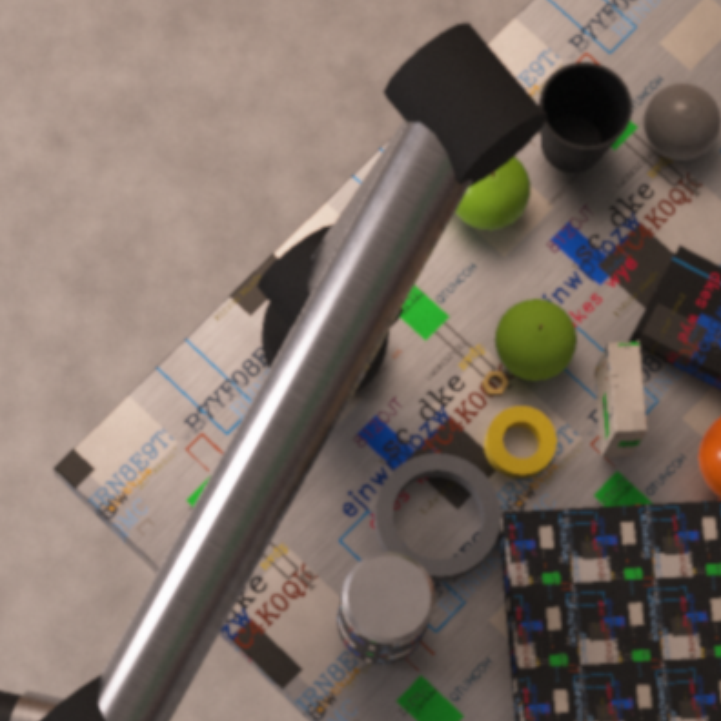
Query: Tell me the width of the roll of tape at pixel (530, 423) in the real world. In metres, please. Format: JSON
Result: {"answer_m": 0.06}
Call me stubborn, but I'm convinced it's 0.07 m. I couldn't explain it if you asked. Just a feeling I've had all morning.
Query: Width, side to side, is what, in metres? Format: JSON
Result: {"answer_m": 0.06}
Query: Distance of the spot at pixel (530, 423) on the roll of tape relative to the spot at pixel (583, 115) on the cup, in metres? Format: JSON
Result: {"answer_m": 0.29}
